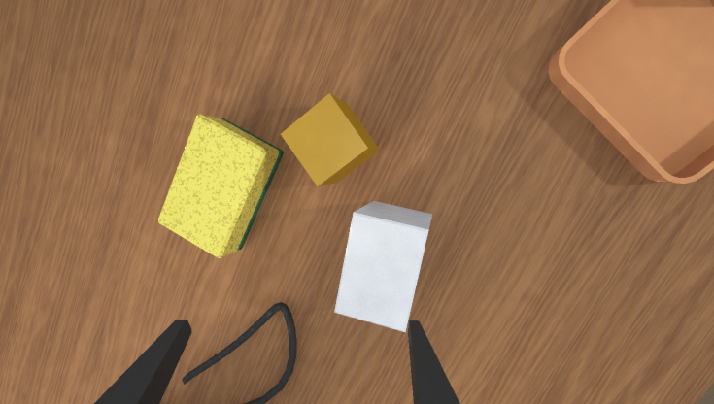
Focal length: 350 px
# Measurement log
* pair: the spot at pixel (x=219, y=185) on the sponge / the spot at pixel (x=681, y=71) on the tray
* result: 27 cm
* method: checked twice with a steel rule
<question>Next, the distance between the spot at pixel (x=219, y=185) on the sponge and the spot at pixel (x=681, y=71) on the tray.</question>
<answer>The answer is 27 cm.</answer>
